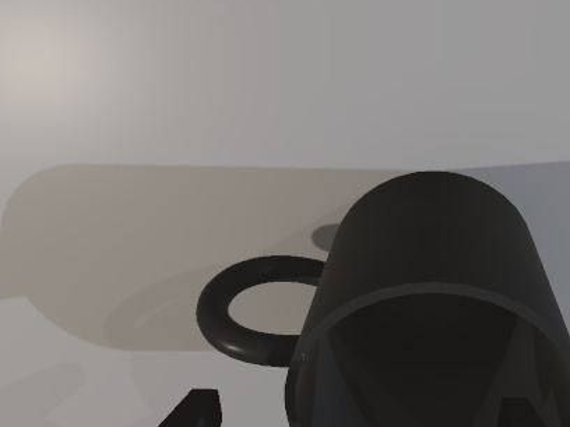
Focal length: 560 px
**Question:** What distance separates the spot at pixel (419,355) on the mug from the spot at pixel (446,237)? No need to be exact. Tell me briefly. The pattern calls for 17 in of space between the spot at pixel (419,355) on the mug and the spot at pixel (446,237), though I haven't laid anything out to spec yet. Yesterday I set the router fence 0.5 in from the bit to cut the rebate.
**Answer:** approx 4 in

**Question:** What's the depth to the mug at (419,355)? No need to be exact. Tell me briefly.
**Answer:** Estimated at 9 in.

